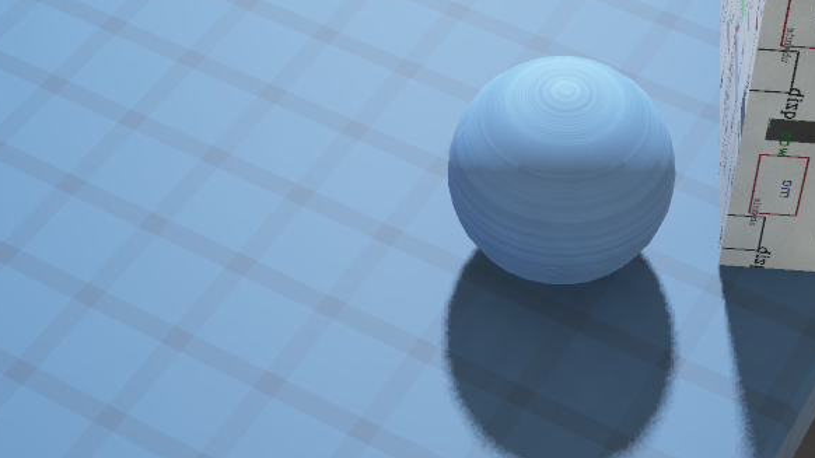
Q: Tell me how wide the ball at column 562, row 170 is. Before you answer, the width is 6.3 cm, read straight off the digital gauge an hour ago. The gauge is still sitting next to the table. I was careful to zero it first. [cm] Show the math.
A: Real size = 6.3 cm (your figure)
So the width is 6.3 cm.
